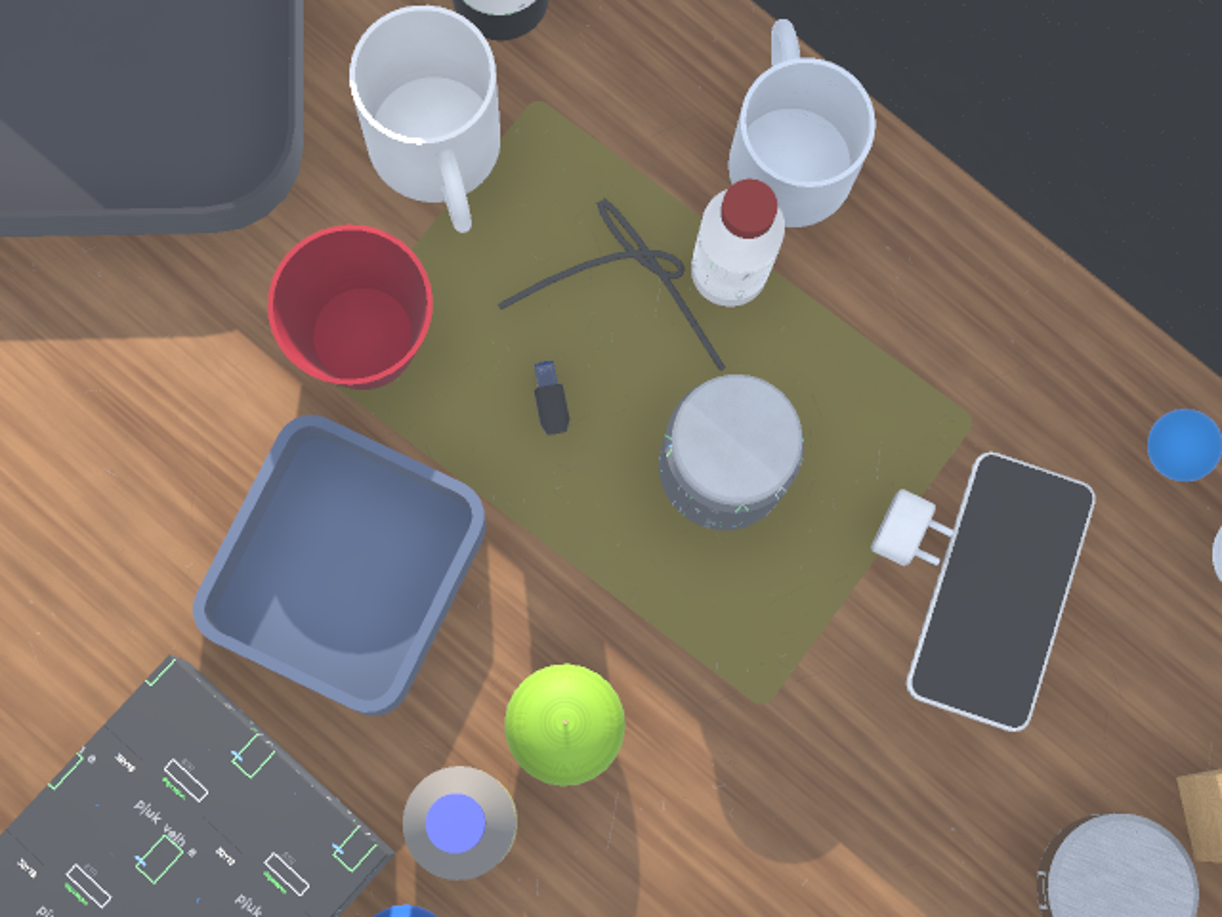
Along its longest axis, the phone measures 6 inches.
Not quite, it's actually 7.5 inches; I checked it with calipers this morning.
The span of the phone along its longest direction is 7.5 inches.
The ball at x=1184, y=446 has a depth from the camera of 56.2 inches.
